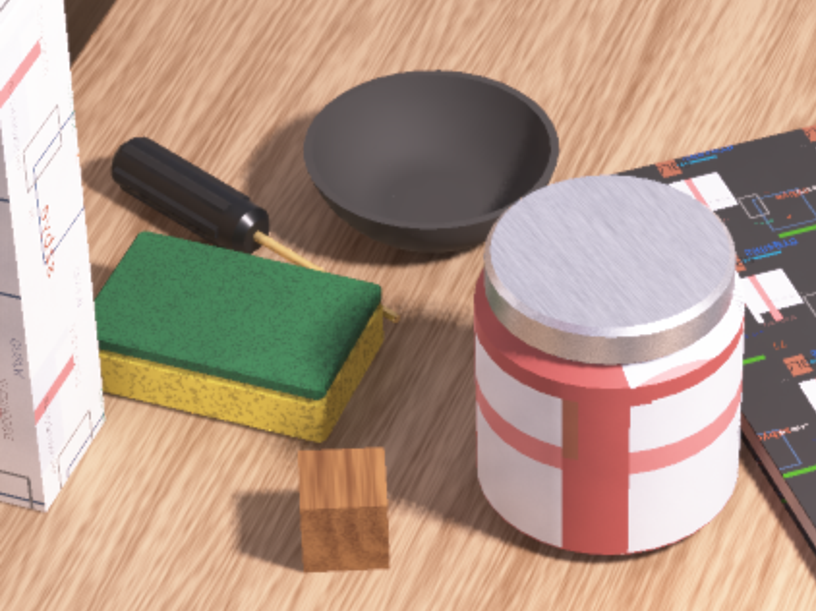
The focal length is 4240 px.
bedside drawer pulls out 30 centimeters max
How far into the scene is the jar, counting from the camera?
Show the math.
True span: about 8.4 cm
Edge pixels: (476, 365), (741, 365)
Span in the image = 741 - 476 = 265 px
Depth = focal length * true span / span in the image = 4240 * 8.4 / 265 = 134.4 cm
